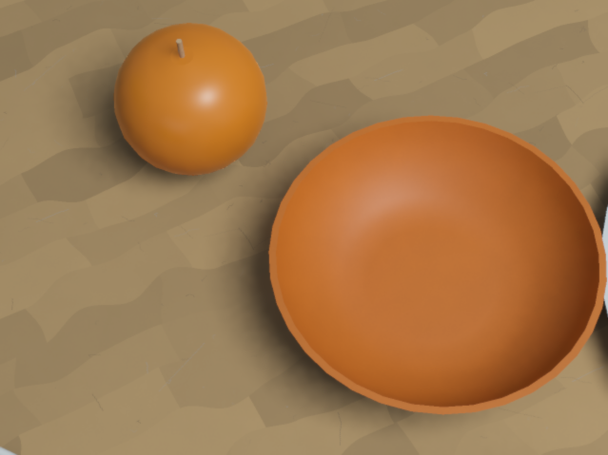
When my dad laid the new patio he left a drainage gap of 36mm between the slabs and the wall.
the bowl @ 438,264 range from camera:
479mm.
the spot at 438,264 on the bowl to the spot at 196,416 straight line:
128mm.
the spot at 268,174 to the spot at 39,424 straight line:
157mm.
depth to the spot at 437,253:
482mm.
